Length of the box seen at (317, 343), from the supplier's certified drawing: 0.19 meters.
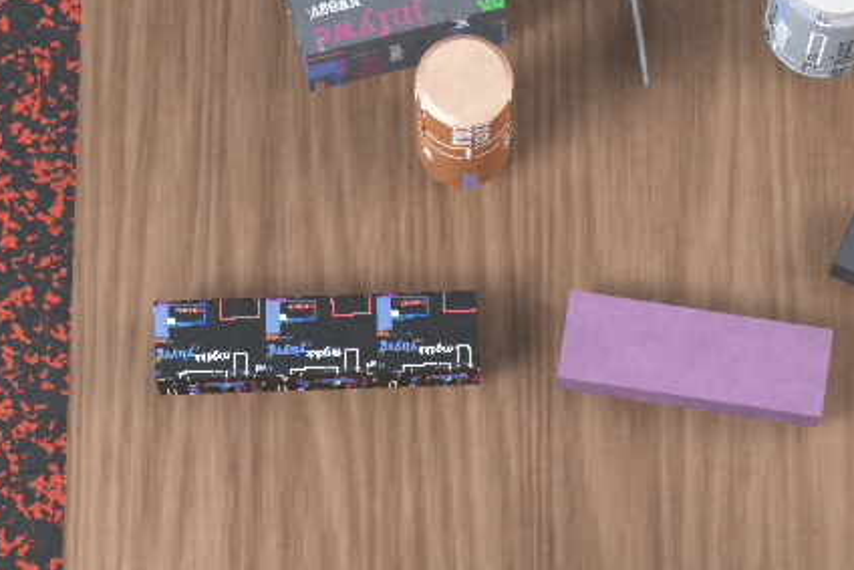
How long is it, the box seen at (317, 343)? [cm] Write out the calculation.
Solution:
True span ≈ 19.0 cm (given)
No estimate is needed, so the answer is 19.0 cm.
